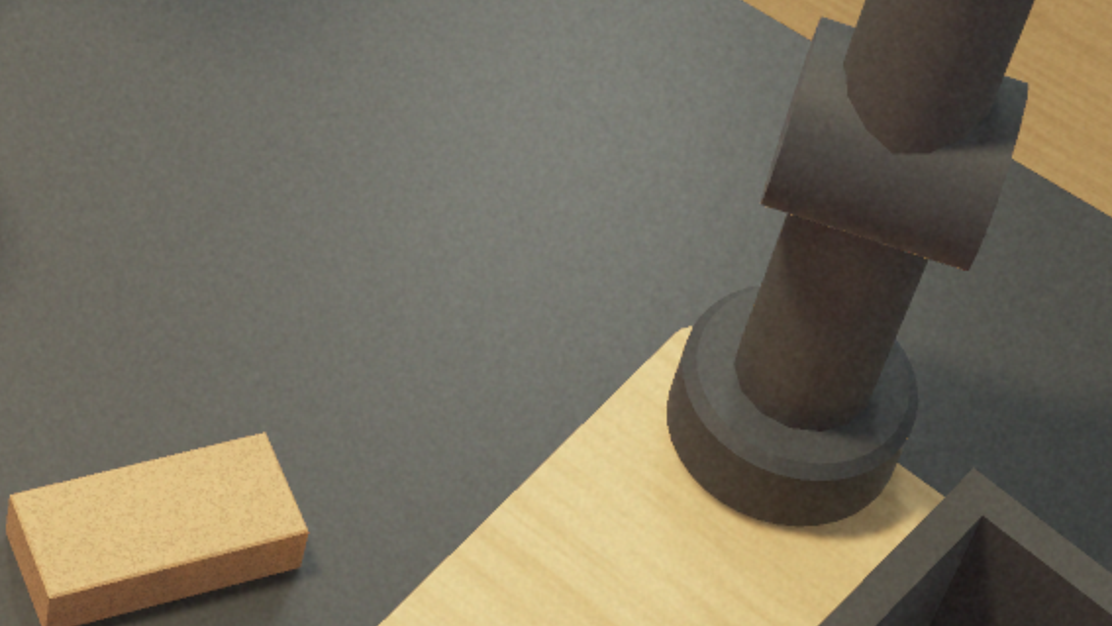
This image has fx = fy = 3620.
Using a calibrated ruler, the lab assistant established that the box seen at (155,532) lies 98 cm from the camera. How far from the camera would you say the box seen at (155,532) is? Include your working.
Depth ≈ 98.0 cm (as stated)
No estimate is needed, so the answer is 98.0 cm.
